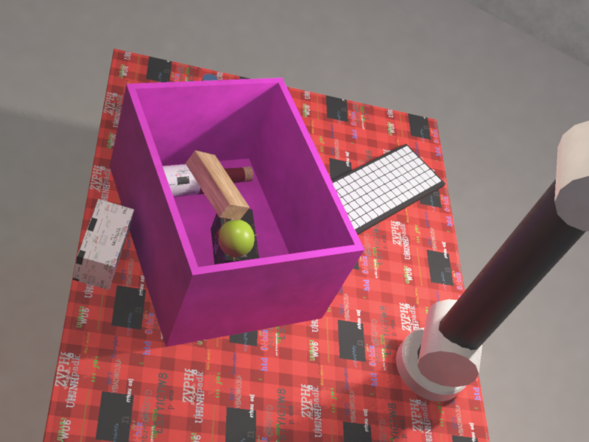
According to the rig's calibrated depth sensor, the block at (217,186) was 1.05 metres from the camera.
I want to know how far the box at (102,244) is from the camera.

1.04 metres from the camera.

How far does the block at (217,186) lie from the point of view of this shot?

Depth: 1.05 metres.

